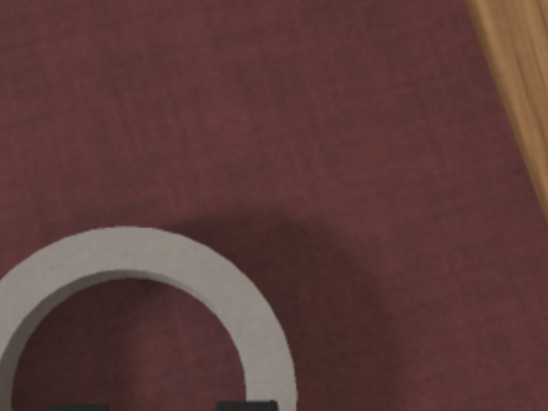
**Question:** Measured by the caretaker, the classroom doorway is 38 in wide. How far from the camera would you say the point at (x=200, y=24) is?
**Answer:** 11 in

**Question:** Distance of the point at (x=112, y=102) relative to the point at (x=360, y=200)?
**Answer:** 4 in

